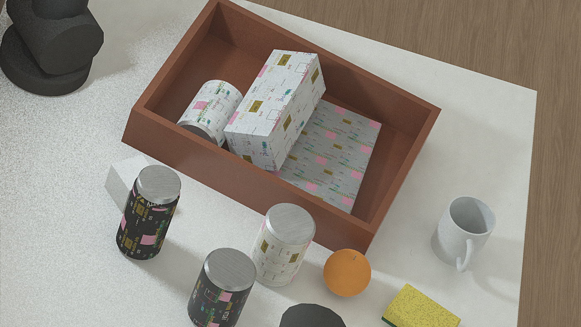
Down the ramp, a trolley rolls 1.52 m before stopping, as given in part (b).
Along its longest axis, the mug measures 0.11 m.
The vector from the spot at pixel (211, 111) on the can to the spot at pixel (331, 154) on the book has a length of 0.21 m.
